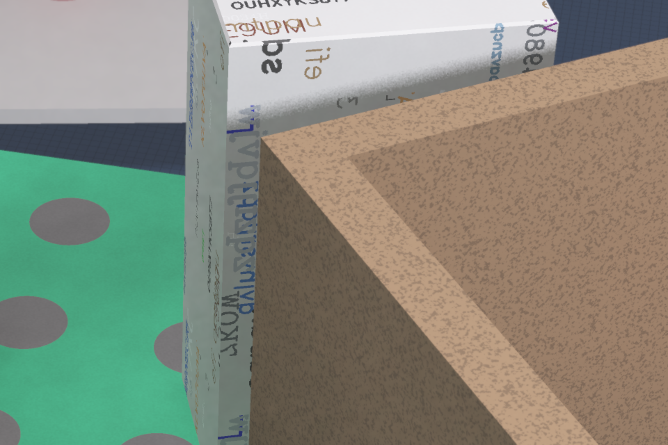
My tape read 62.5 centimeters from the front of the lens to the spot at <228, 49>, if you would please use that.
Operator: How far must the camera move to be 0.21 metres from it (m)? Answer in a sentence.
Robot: It works out to 0.415 metres.
